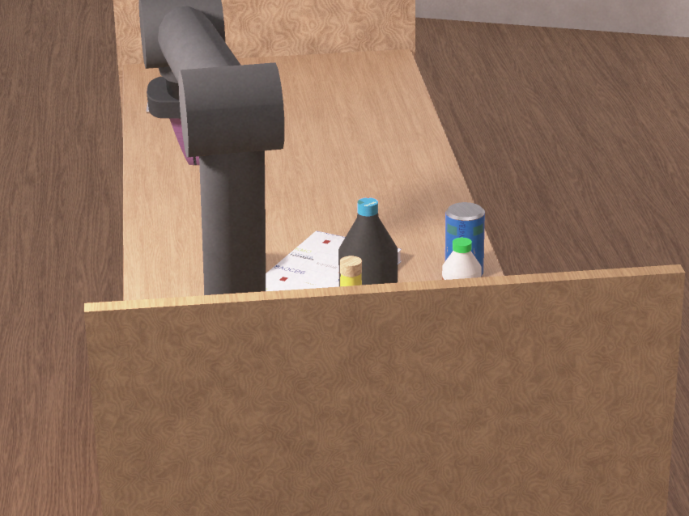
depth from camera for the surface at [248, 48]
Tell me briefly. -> I'd estimate 4.03 metres.
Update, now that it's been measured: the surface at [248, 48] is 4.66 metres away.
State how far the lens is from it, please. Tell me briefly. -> The stated value is 4.66 metres.
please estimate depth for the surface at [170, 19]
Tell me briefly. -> 2.95 metres.
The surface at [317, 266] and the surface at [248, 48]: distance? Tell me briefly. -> 1.26 metres
